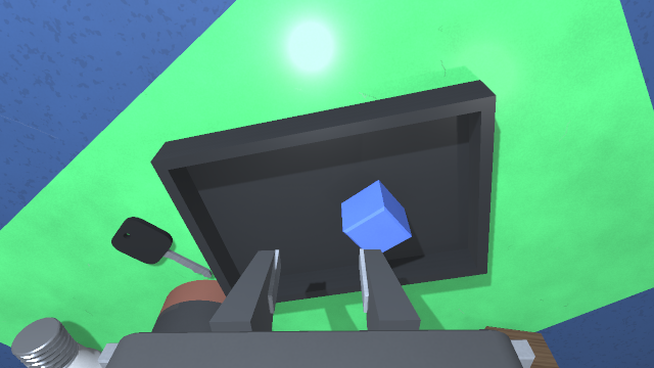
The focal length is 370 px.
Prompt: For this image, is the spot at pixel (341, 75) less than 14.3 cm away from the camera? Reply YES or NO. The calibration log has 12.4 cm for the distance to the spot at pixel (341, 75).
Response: YES

